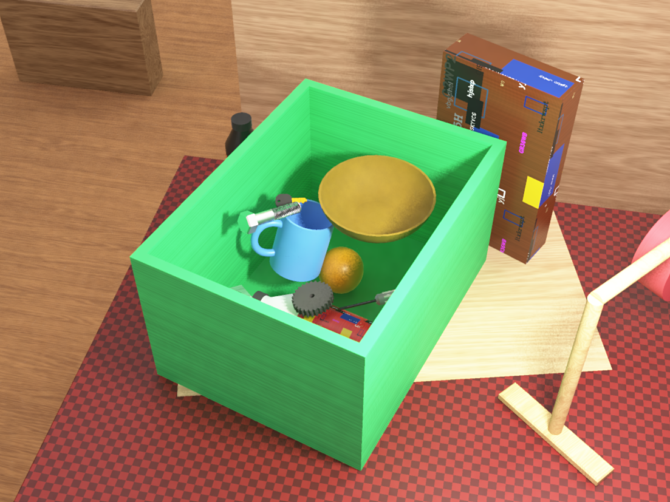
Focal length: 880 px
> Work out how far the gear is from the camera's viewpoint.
112.9 cm
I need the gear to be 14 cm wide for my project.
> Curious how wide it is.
5.2 cm
